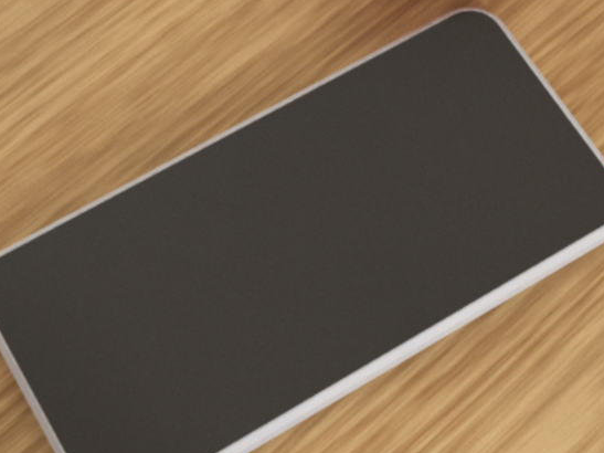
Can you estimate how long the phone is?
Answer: ~5.8 in.
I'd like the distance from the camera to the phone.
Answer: ~13.9 in.
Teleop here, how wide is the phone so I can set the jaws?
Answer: ~2.8 in.
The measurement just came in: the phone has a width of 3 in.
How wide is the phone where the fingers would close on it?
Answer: 3 in.
